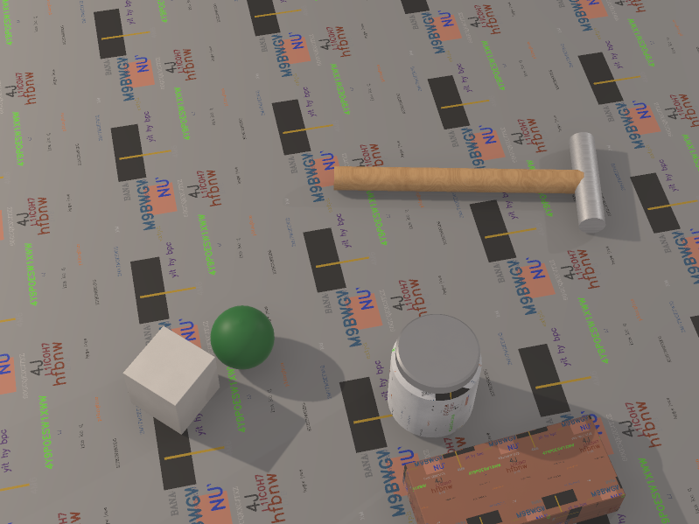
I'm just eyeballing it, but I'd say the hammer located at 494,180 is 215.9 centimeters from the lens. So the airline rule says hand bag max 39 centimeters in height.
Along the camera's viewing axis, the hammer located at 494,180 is 126.6 centimeters out.
